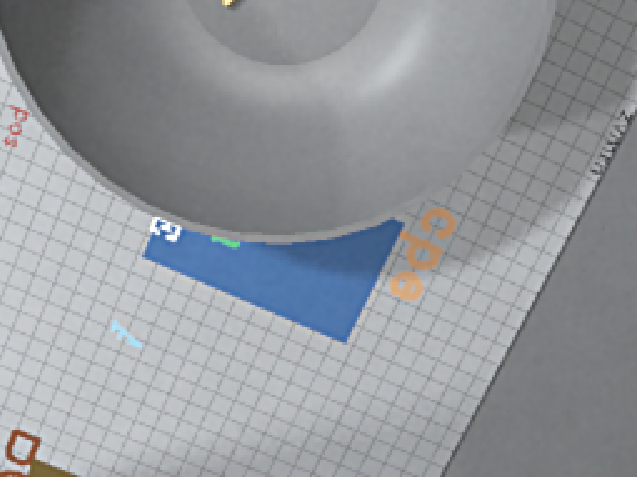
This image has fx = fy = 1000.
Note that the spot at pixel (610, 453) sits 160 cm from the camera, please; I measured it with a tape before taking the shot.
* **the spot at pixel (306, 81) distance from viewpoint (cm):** 46.6
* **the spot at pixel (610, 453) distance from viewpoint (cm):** 160
